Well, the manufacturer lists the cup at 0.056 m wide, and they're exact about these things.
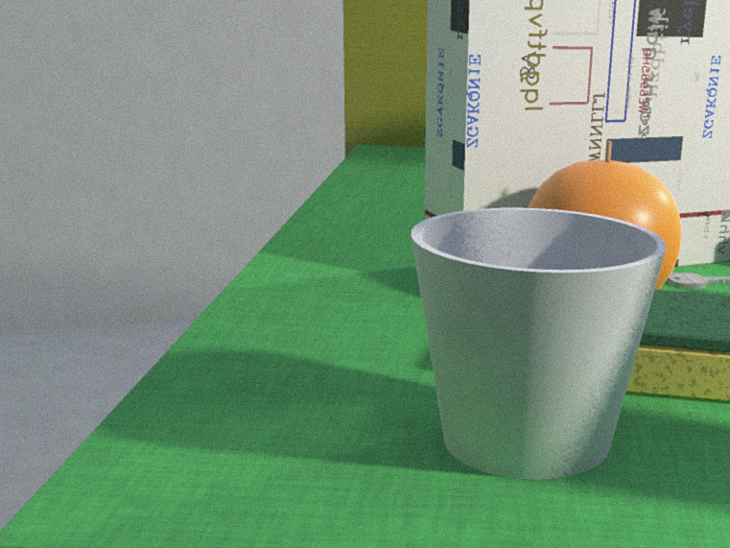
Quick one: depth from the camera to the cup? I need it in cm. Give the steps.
True size ~ 5.6 cm, as given
Edge pixels: (429, 343), (639, 343)
Apparent size = 639 - 429 = 210 px
Focal length ~ 1050 px
Depth = focal length * true size / apparent size = 1050 * 5.6 / 210 = 28.0 cm
